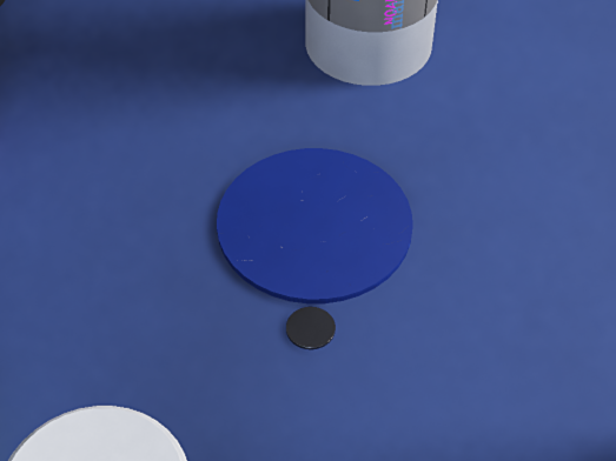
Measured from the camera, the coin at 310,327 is 0.524 metres away.
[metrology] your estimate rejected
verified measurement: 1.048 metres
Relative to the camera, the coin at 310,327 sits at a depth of 1.048 metres.
